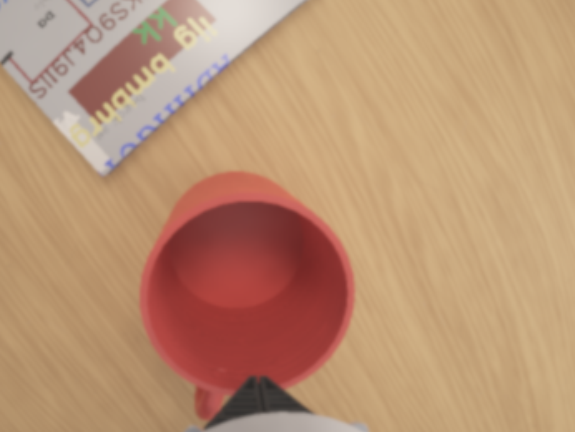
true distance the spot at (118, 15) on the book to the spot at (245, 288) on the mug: 17.4 centimetres.
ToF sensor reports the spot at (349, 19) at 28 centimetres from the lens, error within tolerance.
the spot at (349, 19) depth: 28 centimetres.
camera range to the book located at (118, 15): 24.5 centimetres.
